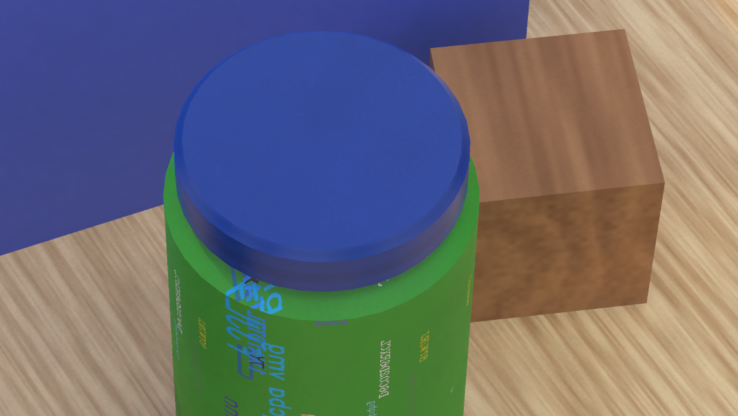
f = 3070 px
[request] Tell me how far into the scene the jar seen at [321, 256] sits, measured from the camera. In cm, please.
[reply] around 67.2cm
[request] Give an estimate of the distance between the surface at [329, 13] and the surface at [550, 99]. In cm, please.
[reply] around 6.5cm
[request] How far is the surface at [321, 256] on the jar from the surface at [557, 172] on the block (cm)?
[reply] around 15cm
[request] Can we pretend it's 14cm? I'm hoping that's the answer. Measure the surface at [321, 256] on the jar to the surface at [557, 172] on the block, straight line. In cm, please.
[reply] around 15cm
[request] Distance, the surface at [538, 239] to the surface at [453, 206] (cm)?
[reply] around 13.6cm
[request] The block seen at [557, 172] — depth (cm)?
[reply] around 80.8cm
